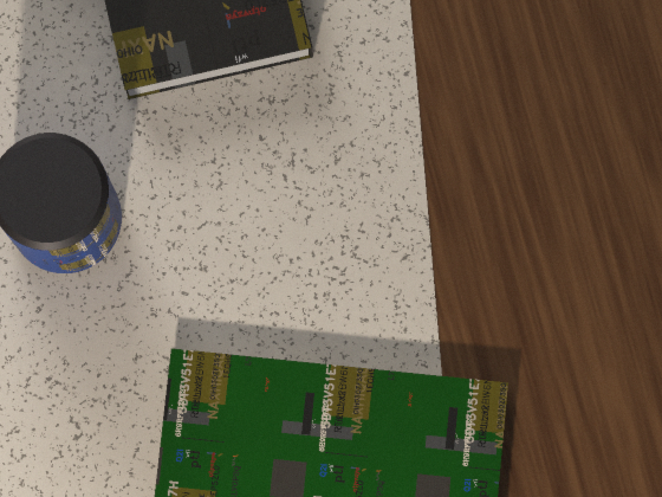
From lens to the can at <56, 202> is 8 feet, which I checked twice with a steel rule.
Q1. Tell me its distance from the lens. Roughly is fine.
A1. 8 feet

